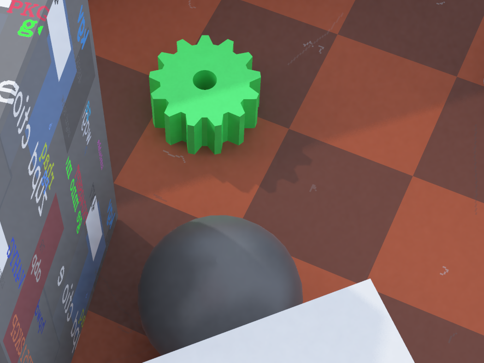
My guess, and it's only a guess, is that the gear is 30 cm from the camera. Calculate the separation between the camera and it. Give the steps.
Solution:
True size ≈ 3.0 cm
Opposite edges: (150, 94), (259, 94)
Size in pixels = 259 − 150 = 109 px
Focal length ≈ 1160 px
Depth = focal length × true size ÷ size in pixels = 1160 × 3.0 ÷ 109 = 31.9 cm
